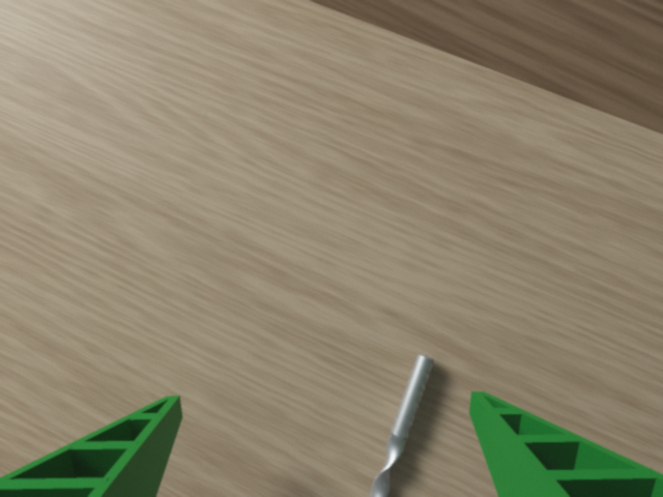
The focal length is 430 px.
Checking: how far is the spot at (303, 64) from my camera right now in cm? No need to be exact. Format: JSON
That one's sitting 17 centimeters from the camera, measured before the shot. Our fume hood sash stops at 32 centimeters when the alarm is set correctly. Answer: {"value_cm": 17}
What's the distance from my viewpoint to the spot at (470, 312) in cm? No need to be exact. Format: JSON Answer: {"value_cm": 15}
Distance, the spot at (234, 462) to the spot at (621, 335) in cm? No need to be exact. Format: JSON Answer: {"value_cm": 14}
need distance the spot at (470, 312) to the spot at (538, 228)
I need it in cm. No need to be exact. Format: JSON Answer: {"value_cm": 4}
